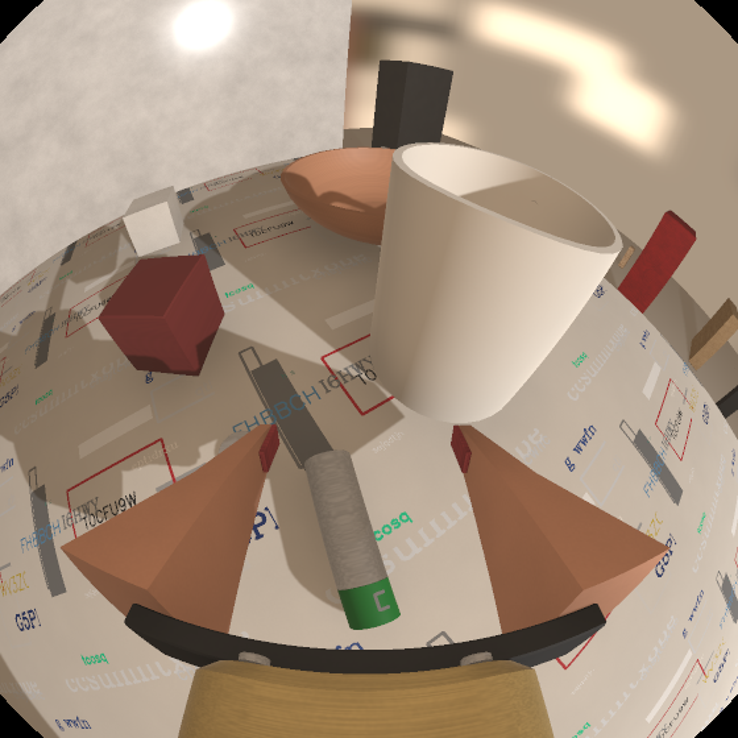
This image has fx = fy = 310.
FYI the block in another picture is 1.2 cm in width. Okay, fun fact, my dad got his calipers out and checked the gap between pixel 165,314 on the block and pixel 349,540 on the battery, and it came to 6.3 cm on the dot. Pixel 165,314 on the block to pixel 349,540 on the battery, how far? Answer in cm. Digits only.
6.3
